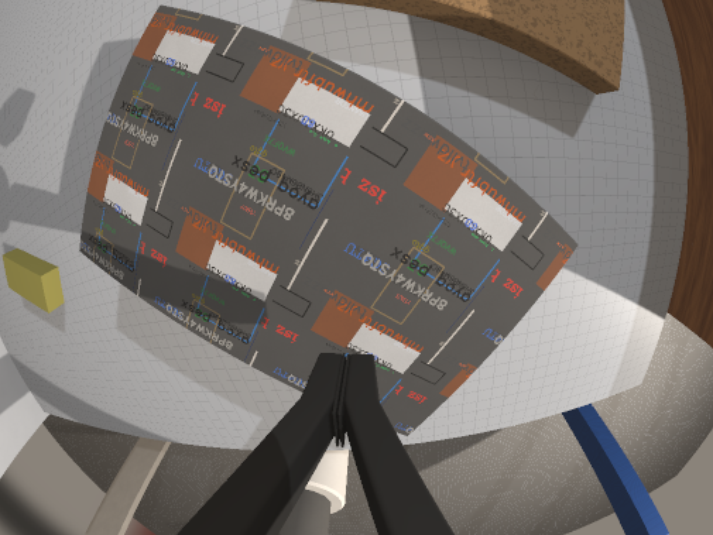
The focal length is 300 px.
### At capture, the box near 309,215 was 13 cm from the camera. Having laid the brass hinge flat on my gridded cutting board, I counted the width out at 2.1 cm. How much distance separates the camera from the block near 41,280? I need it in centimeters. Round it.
That's 19 cm.

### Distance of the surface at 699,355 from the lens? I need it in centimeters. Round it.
127 cm.

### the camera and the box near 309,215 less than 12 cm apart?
no

